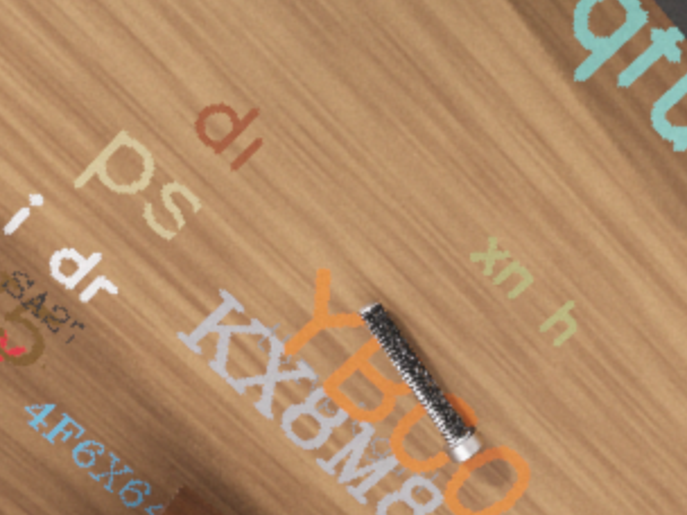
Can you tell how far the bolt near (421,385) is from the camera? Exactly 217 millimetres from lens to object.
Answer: 217 millimetres.
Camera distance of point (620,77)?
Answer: 200 millimetres.
